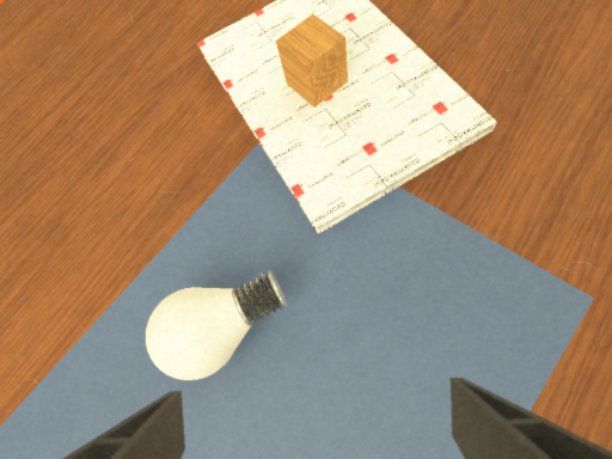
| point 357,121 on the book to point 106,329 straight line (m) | 0.24 |
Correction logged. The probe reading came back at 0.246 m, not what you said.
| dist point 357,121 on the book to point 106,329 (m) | 0.246 |
